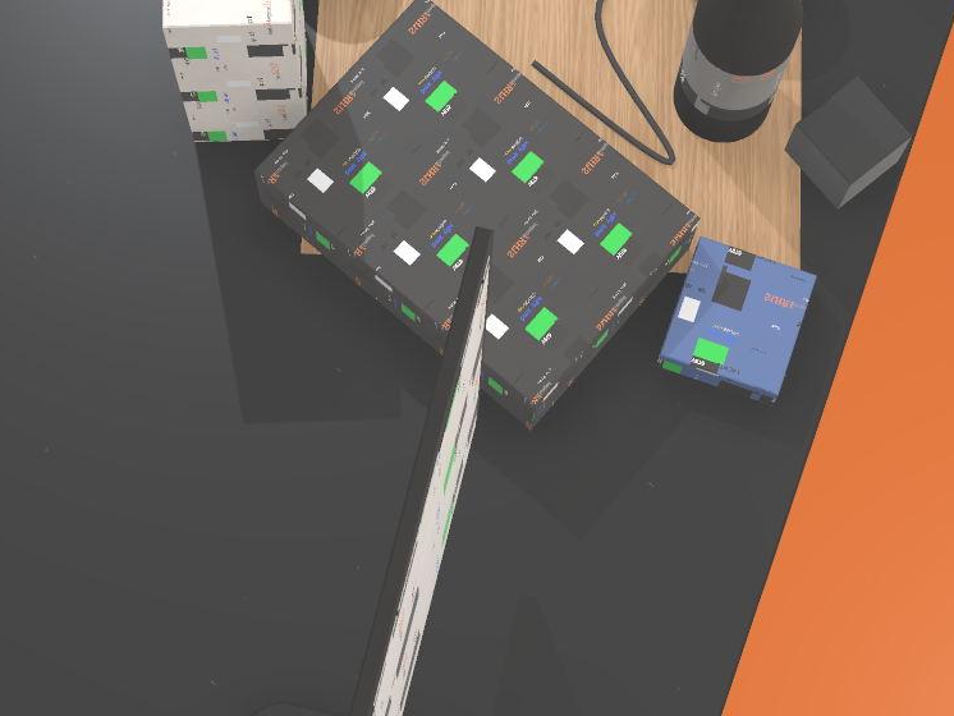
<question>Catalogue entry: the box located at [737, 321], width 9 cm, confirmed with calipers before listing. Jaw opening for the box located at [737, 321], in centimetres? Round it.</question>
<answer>9 cm</answer>
